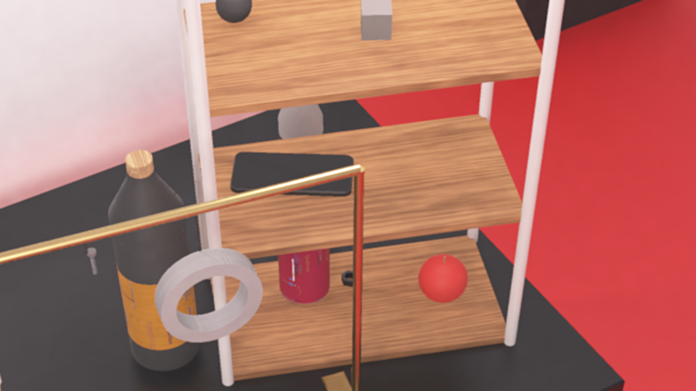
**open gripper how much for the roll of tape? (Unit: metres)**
0.11 metres

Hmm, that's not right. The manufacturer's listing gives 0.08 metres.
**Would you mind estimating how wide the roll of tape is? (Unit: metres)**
0.08 metres

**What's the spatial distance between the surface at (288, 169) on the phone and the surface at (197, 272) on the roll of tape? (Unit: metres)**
0.25 metres

